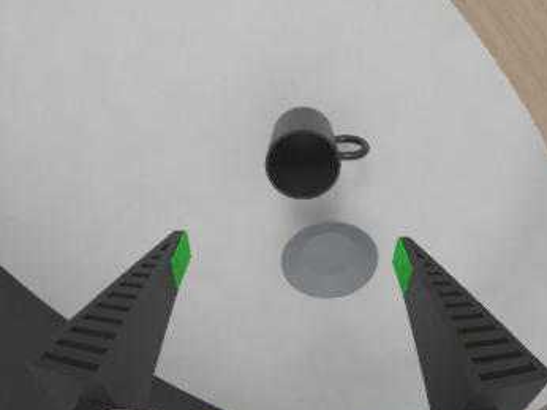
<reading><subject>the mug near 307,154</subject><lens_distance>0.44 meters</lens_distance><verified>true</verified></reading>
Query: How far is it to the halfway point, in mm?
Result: 220 millimeters.
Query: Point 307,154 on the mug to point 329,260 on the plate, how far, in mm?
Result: 170 millimeters.
